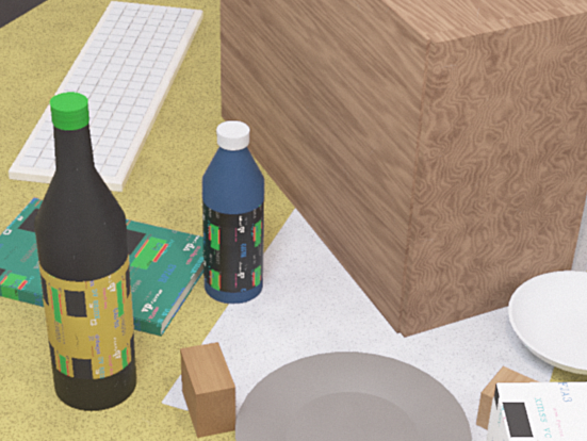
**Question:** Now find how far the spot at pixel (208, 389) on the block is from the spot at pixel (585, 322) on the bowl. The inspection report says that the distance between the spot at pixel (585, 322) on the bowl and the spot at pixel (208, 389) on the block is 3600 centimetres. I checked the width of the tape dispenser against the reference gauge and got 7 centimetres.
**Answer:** I think there's been a mix-up: it looks like 40 centimetres, not 3600 centimetres.

